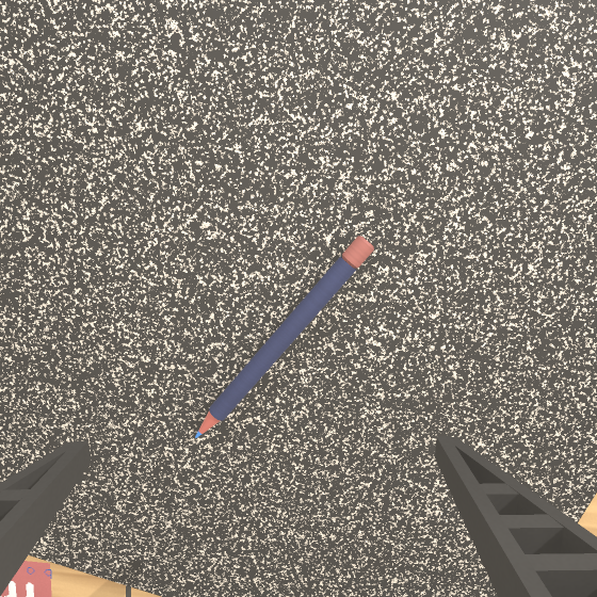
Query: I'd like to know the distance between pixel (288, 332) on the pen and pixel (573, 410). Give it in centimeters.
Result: 12.5cm
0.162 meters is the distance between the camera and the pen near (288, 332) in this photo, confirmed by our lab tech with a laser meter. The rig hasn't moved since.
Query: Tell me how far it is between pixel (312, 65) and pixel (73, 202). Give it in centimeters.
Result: 10cm
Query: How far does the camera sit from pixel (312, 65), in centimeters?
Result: 14.7cm
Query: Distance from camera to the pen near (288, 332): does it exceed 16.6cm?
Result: nope
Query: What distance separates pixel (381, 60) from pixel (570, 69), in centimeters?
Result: 6.4cm
